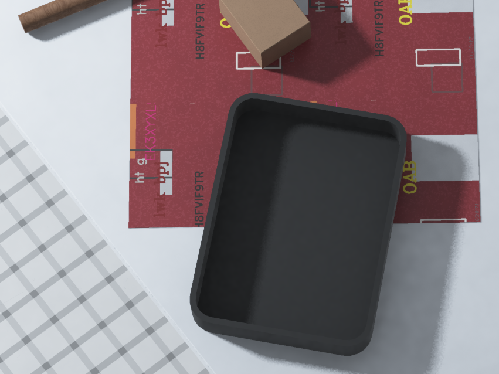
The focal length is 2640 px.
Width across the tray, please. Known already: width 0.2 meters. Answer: 0.2 meters
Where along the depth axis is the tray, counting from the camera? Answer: 2.9 meters
